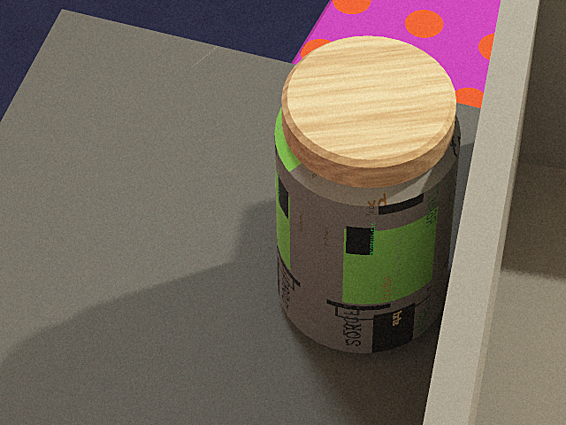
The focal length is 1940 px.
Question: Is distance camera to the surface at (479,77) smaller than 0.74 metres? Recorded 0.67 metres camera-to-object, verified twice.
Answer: yes

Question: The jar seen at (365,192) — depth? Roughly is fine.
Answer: 0.54 metres

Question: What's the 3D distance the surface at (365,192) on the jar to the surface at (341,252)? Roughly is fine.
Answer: 0.03 metres

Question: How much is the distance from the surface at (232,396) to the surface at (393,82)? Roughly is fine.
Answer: 0.11 metres

